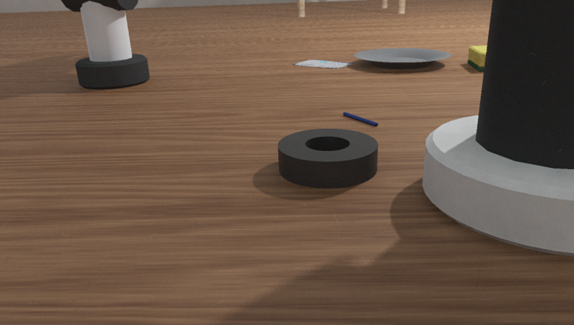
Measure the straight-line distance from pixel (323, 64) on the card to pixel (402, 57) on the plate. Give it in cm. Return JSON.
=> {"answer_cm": 13.6}
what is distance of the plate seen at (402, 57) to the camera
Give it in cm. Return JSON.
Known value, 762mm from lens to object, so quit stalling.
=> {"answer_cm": 76.2}
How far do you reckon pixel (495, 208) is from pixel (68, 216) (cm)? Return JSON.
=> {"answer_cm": 24.2}
